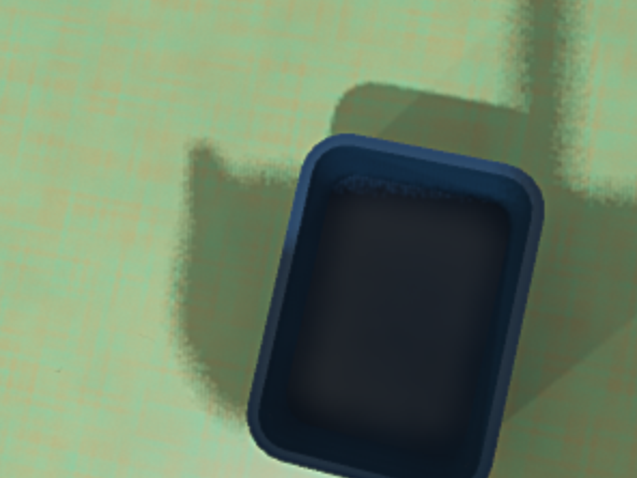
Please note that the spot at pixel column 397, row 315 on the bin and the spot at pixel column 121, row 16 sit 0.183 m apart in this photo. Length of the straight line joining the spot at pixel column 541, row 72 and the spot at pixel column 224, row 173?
0.142 m
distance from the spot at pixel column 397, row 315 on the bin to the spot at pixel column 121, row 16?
0.183 m
